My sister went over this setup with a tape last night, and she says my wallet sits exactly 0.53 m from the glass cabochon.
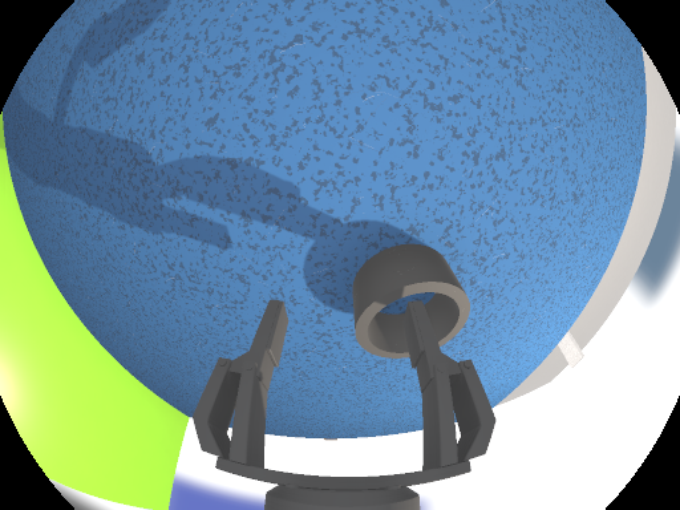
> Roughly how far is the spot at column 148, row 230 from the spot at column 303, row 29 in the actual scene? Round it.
0.22 m
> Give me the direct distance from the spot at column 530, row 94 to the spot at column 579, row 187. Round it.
0.13 m
